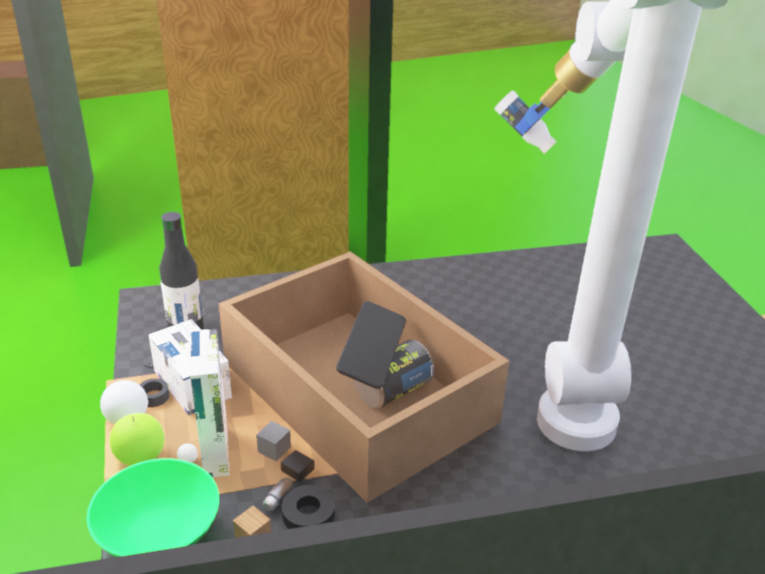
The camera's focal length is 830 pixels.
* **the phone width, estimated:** 7.5 centimetres
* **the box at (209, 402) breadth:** 3.8 centimetres
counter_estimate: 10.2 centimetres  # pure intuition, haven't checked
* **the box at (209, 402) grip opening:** 3.8 centimetres
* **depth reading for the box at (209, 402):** 108.8 centimetres
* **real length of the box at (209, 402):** 20.7 centimetres
